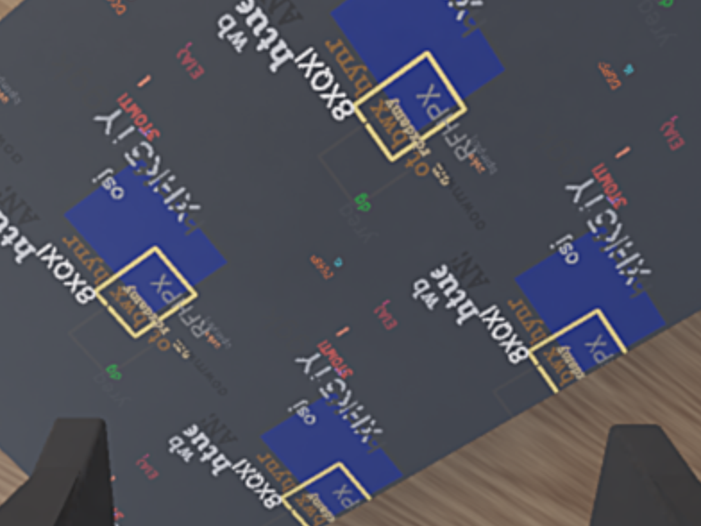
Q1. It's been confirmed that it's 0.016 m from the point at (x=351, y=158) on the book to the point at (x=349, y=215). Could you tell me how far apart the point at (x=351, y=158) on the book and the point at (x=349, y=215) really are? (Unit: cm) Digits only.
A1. 1.6

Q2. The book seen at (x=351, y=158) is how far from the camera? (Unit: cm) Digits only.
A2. 20.9

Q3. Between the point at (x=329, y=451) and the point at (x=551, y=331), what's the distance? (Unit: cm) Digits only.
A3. 7.5

